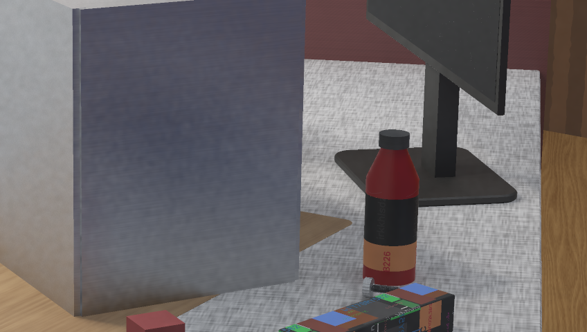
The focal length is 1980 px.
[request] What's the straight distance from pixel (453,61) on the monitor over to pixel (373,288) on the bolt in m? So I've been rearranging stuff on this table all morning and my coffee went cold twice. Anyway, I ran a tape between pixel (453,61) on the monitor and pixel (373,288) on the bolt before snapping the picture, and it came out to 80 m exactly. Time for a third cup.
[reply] 80 m can't be right. It looks like about 0.37 m.
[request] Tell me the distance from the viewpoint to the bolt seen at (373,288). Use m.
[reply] Looks like 1.91 m.
